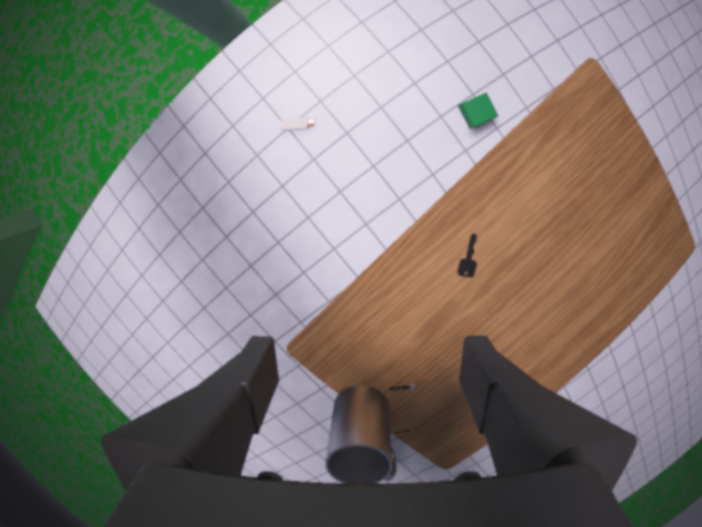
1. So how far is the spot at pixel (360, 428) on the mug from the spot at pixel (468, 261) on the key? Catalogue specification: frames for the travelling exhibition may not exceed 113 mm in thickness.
227 mm.
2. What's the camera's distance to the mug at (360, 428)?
372 mm.
